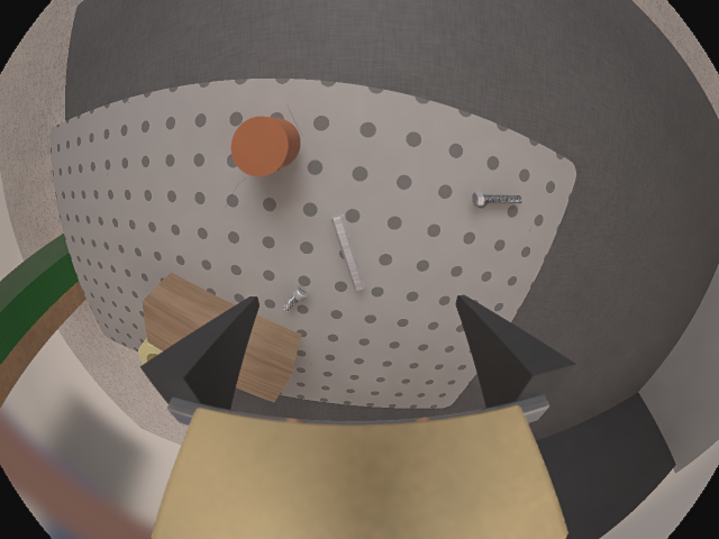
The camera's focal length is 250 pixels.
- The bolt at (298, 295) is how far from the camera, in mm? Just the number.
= 188
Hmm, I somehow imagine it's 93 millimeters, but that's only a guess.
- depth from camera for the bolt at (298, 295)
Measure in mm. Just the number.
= 188
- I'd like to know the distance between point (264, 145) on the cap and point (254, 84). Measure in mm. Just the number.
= 54
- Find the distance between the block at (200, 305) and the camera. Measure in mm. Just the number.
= 185
